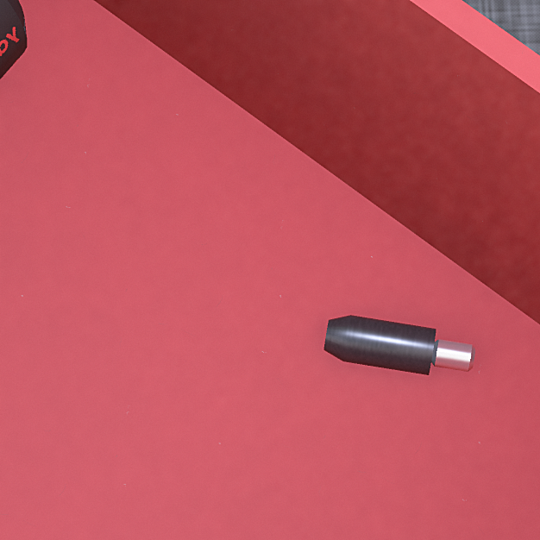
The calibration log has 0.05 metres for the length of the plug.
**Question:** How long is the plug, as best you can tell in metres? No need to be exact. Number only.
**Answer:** 0.05

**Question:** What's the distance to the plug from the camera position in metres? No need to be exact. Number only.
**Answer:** 1.08

